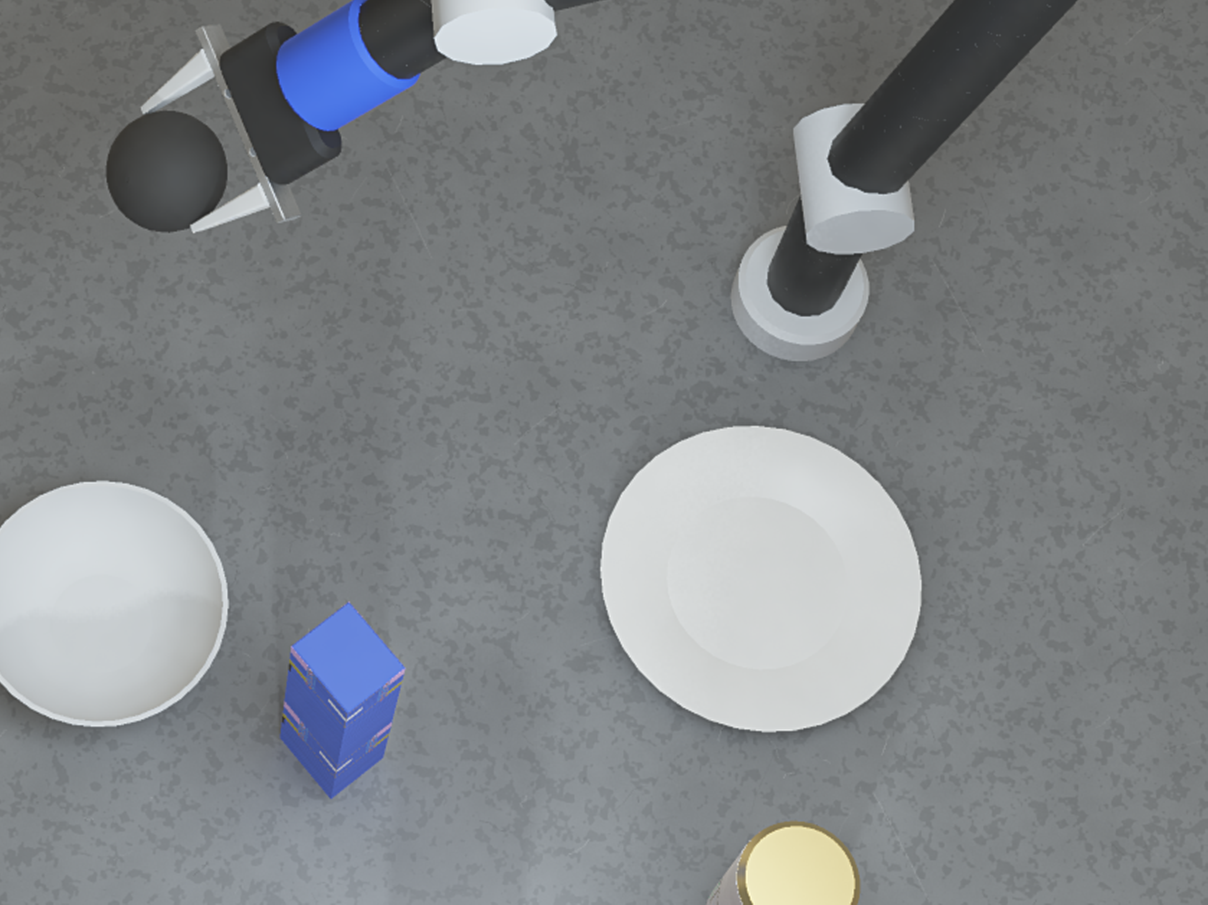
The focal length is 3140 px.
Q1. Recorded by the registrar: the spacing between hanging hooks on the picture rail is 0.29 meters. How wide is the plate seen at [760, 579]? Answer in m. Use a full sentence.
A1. The width across the plate seen at [760, 579] works out to 0.2 meters.

